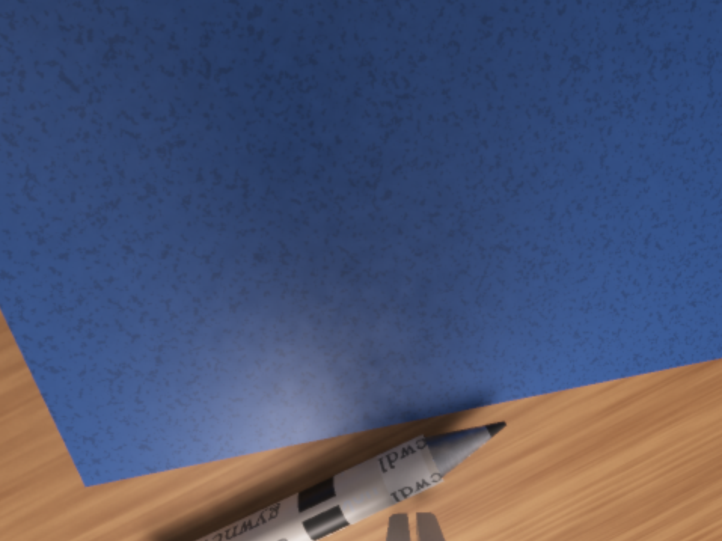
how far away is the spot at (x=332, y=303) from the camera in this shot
approx. 10.5 cm
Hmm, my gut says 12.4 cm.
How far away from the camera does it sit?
approx. 10.5 cm
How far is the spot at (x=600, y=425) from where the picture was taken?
approx. 13 cm
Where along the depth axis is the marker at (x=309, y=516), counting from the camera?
approx. 11 cm
